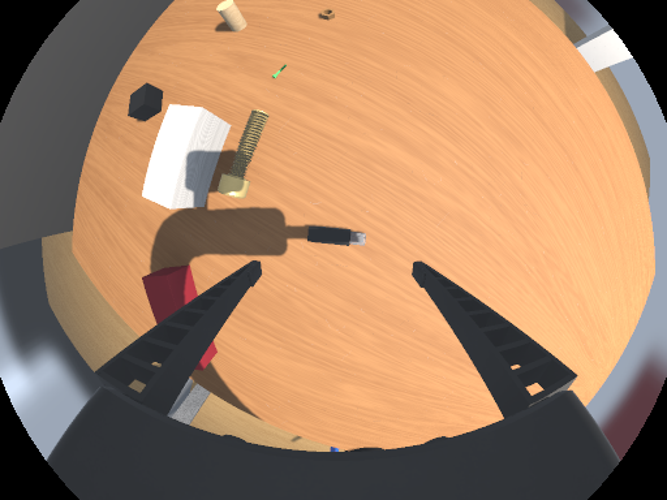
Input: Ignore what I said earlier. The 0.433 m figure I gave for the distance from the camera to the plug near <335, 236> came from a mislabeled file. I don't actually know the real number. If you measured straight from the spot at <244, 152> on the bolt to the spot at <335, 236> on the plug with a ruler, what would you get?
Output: 0.122 m
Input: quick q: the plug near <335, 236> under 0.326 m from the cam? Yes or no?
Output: yes
